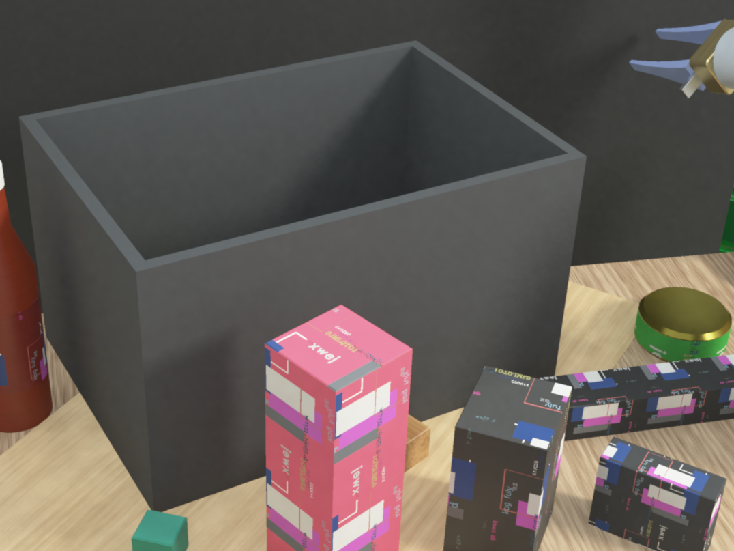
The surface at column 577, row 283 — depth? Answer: ~1268 mm.
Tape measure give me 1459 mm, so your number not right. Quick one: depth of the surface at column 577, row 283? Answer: 1459 mm.
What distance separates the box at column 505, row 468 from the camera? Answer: ~1020 mm.
